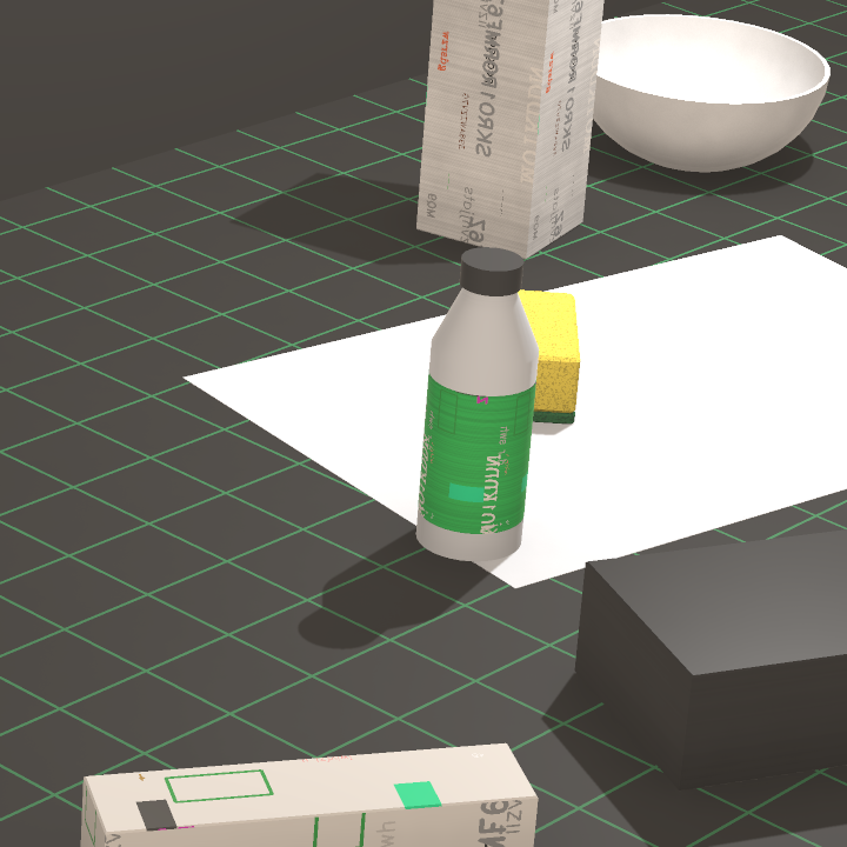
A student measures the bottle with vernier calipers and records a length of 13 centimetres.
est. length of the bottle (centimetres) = 13
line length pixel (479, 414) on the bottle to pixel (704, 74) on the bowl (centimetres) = 57
